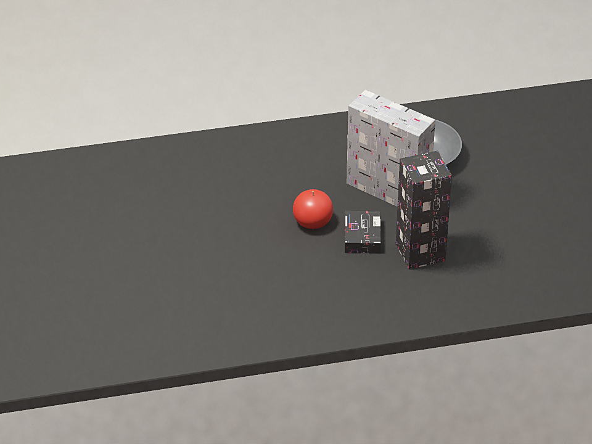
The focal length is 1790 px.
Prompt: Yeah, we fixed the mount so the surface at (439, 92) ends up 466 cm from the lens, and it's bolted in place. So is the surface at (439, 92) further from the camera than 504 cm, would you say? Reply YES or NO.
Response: NO

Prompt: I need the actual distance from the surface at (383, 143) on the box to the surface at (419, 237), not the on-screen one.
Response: about 19 cm

